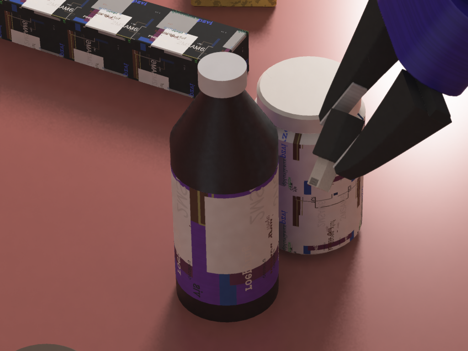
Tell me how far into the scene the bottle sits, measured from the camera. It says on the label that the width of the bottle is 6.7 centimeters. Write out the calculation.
Physical span ≈ 6.7 cm (given)
Opposite edges: (171, 187), (278, 186)
Span in pixels = √((278 − 171)² + (187 − 186)²) = 107 px
Focal length ≈ 2070 px
Depth = focal length × physical span / span in pixels = 2070 × 6.7 / 107 = 129.6 cm
